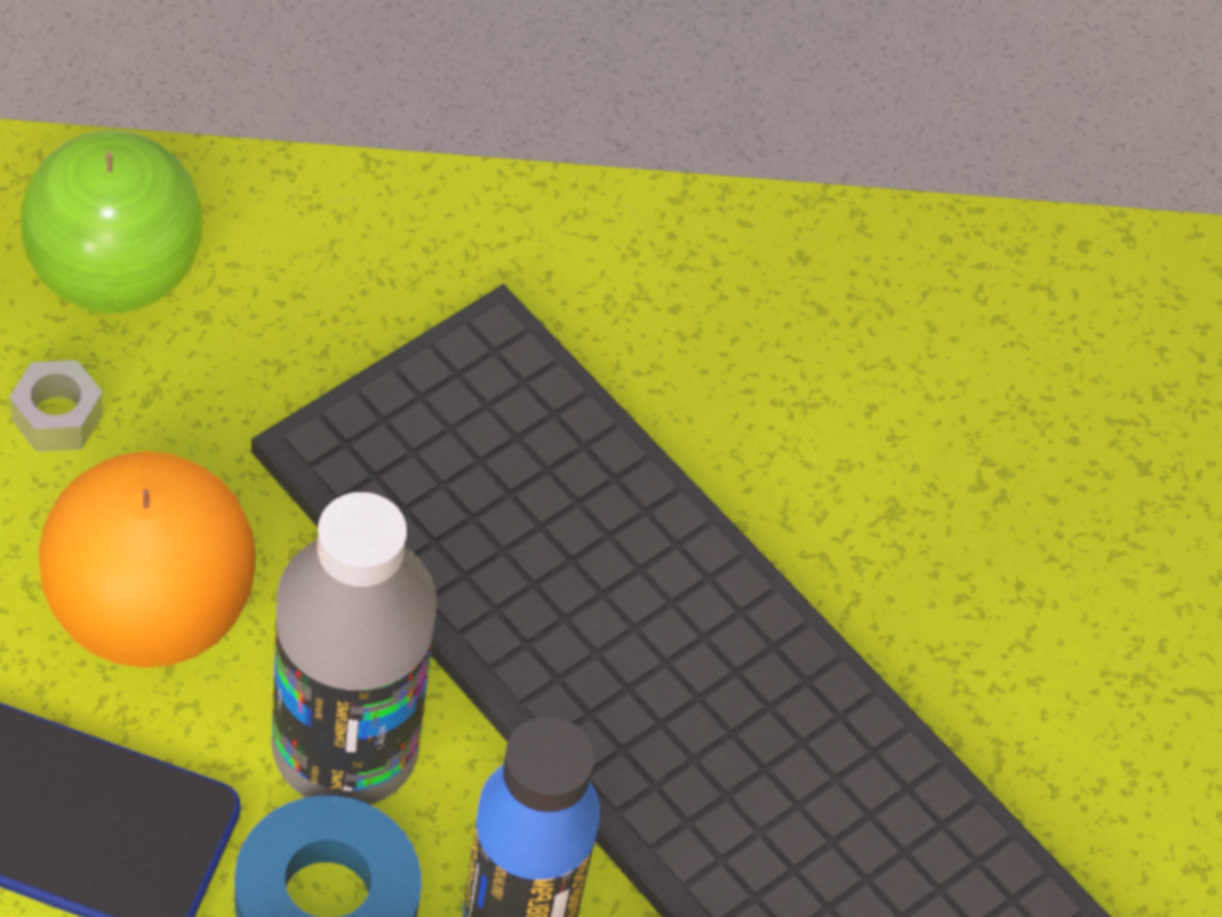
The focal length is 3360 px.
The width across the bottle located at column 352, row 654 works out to 55 millimetres.
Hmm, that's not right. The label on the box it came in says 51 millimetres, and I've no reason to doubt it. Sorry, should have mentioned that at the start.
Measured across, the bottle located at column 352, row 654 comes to 51 millimetres.
